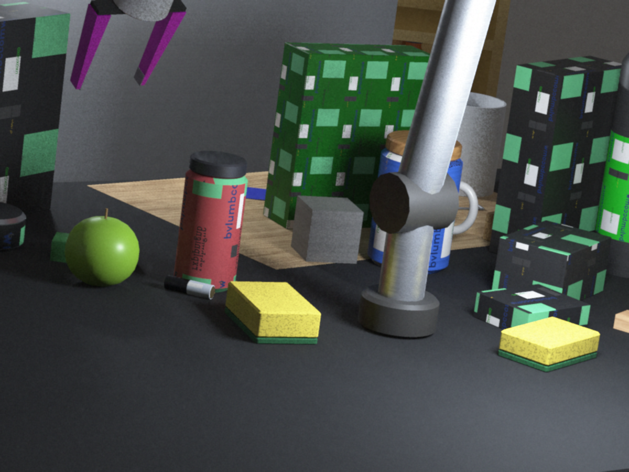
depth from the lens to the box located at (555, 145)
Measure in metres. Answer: 2.72
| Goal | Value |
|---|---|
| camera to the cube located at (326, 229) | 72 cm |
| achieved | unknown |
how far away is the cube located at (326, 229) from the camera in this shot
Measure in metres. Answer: 2.65
